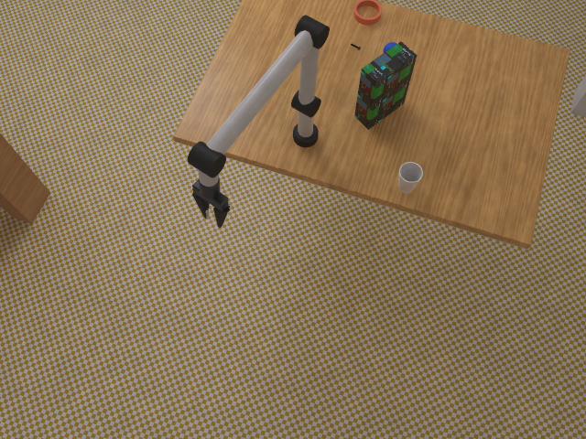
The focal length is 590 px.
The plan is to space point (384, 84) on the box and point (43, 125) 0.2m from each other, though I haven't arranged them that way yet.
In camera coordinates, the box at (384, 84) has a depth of 1.6m.
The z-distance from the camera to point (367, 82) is 1.6m.
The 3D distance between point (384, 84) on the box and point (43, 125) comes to 2m.
